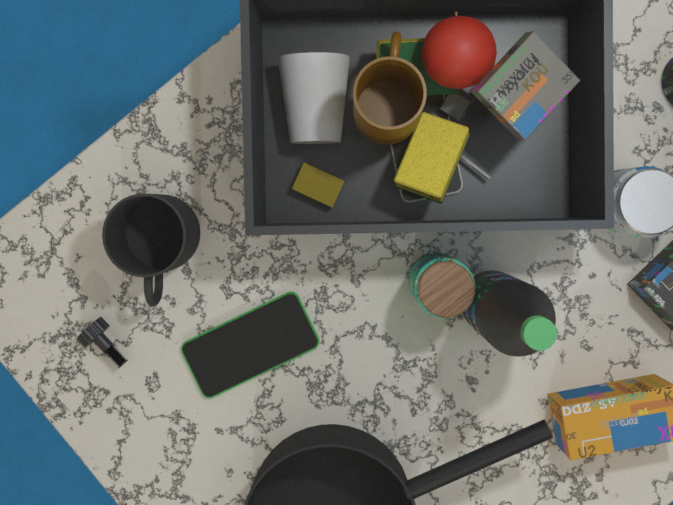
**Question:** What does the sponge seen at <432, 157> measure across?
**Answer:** 58 millimeters.

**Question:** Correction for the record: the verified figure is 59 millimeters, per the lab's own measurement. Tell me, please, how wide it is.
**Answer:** 59 millimeters.

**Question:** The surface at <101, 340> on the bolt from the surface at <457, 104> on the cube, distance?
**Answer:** 509 millimeters.

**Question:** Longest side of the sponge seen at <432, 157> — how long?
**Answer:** 91 millimeters.

